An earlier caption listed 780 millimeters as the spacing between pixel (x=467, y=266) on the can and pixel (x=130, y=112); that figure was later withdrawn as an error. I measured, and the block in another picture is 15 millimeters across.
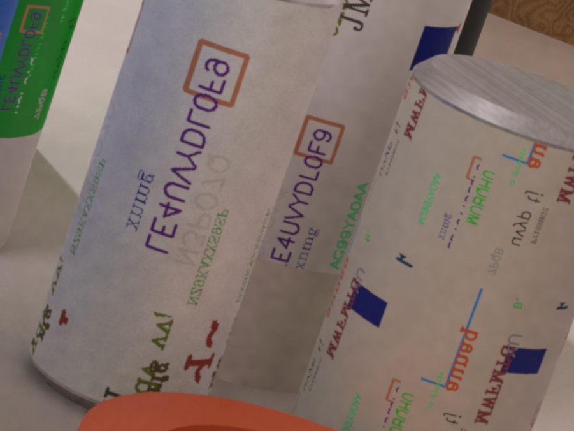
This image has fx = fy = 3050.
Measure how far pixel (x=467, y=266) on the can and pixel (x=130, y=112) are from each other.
About 101 millimeters, straight-line.

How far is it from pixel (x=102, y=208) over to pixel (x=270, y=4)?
About 76 millimeters apart.

